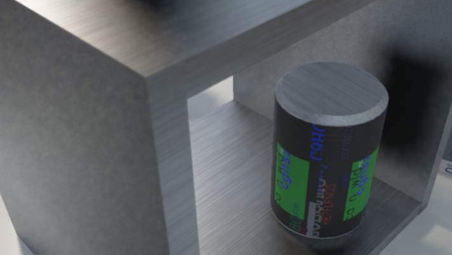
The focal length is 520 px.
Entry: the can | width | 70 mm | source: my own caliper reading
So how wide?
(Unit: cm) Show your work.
Real span = 7.0 cm (given)
So the width is 7.0 cm.
